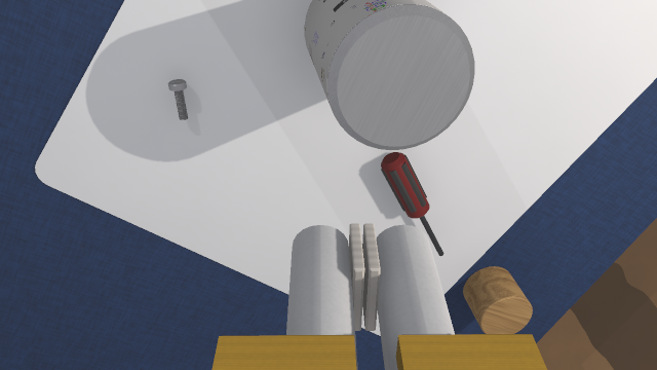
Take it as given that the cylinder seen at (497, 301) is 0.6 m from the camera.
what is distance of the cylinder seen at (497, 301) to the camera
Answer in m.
It's 0.6 m.
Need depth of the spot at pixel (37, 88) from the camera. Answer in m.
The camera is 0.466 m from the spot at pixel (37, 88).
